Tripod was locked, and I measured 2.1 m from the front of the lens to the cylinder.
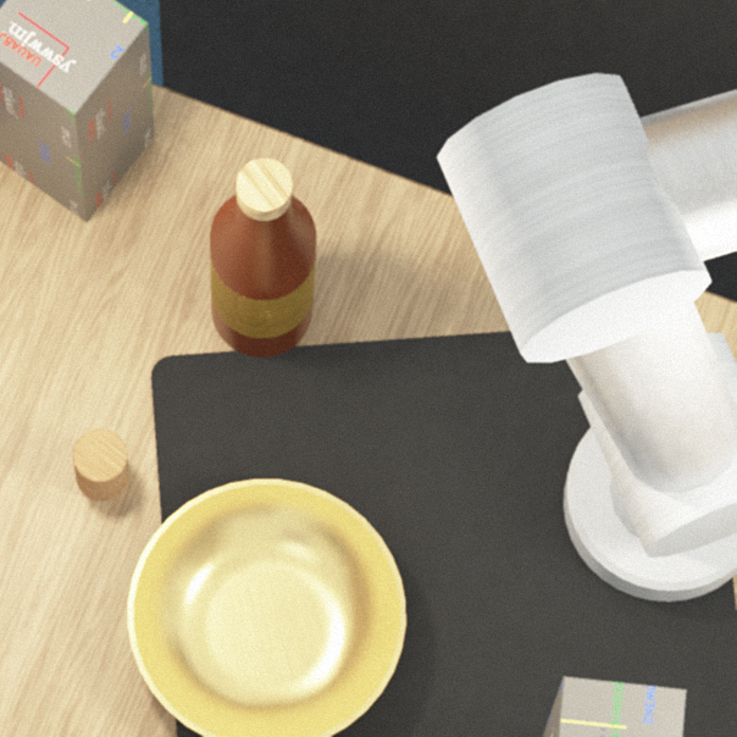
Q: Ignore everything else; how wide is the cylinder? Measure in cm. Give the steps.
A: Depth = 210.0 cm, as given
Edge pixels: (75, 467), (127, 462)
Span in pixels = √((127 − 75)² + (467 − 462)²) = 52 px
Focal length ≈ 4340 px
True span = depth × span in pixels ÷ focal length = 210.0 × 52 ÷ 4340 = 2.5 cm
